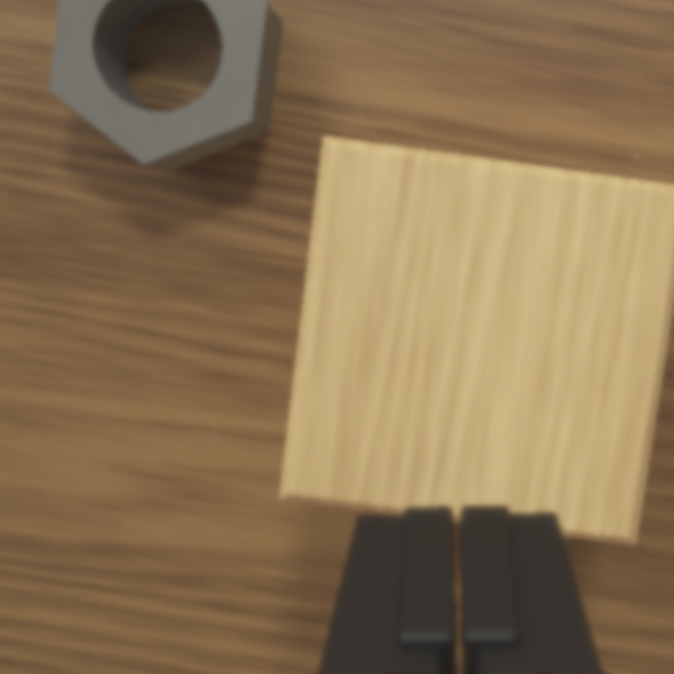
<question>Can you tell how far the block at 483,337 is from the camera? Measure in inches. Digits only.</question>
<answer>6.6</answer>
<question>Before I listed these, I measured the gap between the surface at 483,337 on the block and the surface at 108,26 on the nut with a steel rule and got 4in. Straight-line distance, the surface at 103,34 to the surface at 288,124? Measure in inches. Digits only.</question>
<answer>1.6</answer>
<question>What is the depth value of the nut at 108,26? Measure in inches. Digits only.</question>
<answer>8.4</answer>
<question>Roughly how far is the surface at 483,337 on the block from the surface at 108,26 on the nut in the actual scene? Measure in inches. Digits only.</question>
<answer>4</answer>
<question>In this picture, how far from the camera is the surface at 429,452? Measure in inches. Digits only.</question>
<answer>6.7</answer>
